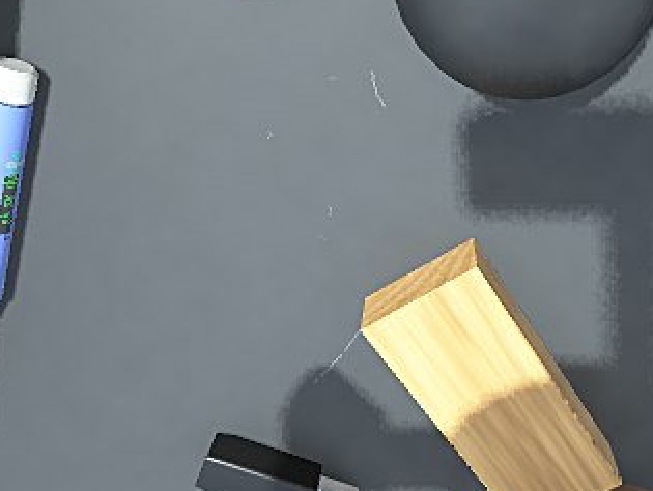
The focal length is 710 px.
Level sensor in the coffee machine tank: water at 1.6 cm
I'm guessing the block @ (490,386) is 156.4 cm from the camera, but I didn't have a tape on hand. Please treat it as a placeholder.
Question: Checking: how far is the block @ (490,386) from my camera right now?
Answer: About 20.7 cm

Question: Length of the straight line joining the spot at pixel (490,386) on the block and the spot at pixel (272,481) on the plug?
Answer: About 8.2 cm

